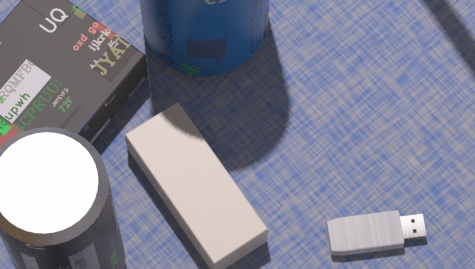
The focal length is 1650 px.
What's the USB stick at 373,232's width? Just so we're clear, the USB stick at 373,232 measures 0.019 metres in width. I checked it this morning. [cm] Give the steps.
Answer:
Actual size = 1.9 cm (from the question)
So the width is 1.9 cm.
